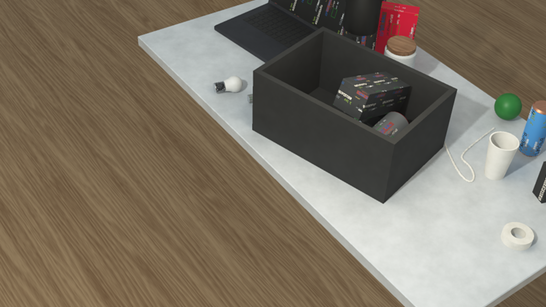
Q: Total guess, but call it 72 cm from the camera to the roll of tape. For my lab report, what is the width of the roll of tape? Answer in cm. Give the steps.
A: Distance ≈ 154.6 cm
Edges: (502, 231), (532, 241)
Size in the image = sqrt((532 - 502)^2 + (241 - 231)^2) = 32 px
Focal length ≈ 740 px
Actual size = distance * size in the image / focal length = 154.6 * 32 / 740 = 6.7 cm
